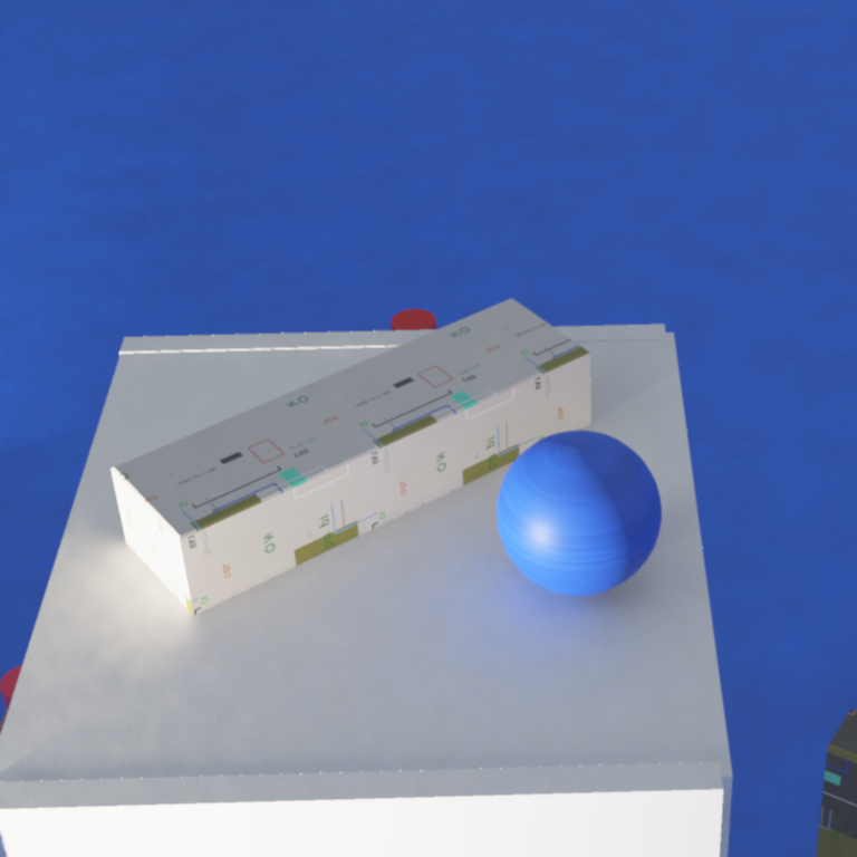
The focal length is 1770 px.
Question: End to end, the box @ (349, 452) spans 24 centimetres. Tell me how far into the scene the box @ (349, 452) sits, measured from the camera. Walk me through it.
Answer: Physical size = 24.0 cm (given)
Endpoints: (133, 549), (589, 356)
Apparent size = sqrt((589 - 133)^2 + (549 - 356)^2) = 495 px
Depth = focal length * physical size / apparent size = 1770 * 24.0 / 495 = 85.8 cm
